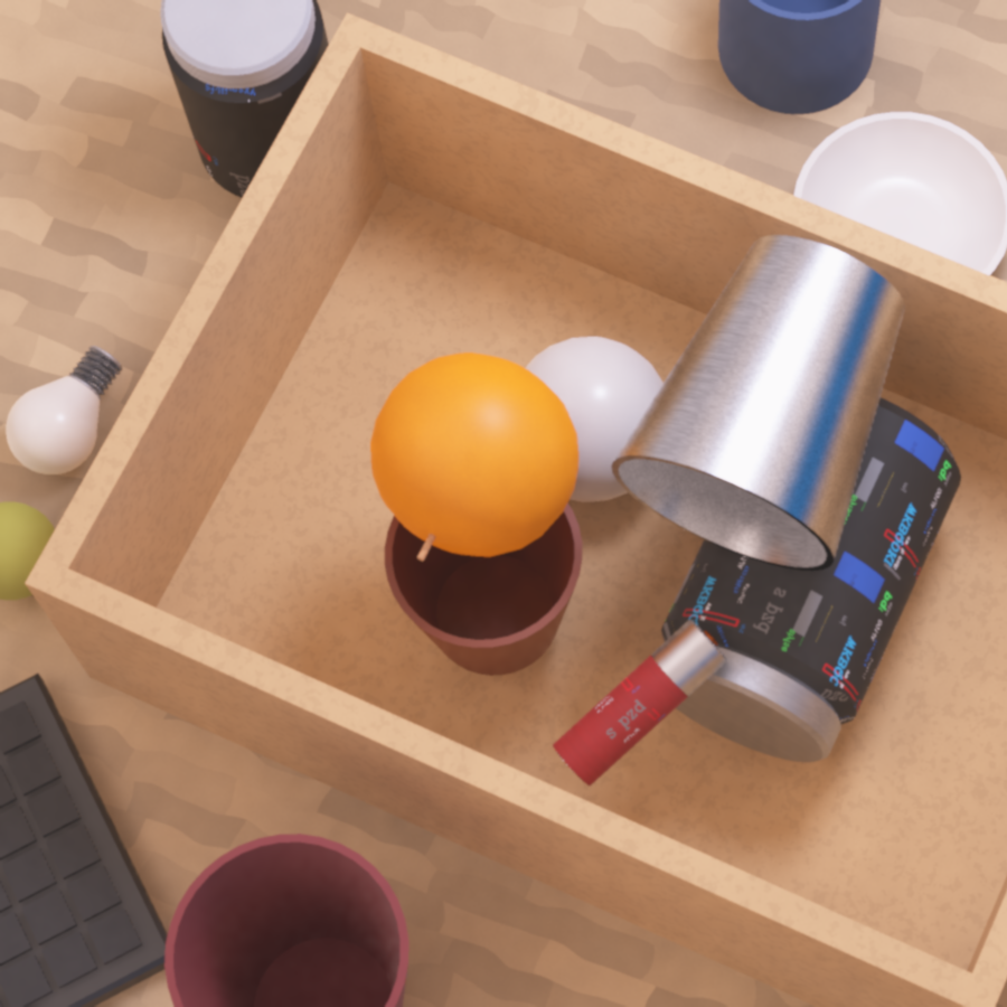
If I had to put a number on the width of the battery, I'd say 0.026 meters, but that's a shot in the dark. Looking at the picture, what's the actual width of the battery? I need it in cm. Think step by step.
Distance: about 103.5 cm
Endpoints: (621, 681), (659, 722)
Size in the image = sqrt((659 - 621)^2 + (722 - 681)^2) = 56 px
Focal length: about 2790 px
True size = distance * size in the image / focal length = 103.5 * 56 / 2790 = 2.1 cm
